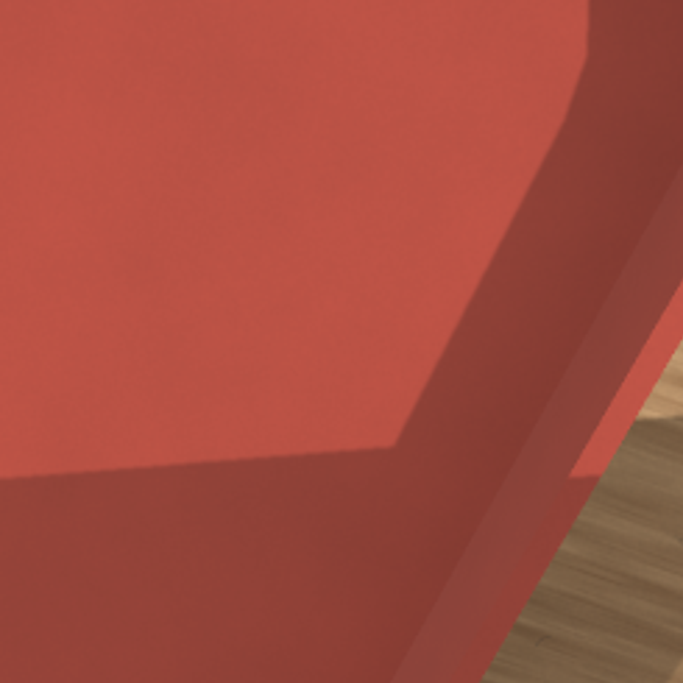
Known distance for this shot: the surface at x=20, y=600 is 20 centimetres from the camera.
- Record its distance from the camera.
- 20 centimetres
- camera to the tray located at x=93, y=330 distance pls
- about 19 centimetres
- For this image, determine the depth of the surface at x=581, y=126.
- about 18.9 centimetres
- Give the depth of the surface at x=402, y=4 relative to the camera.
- about 18.3 centimetres
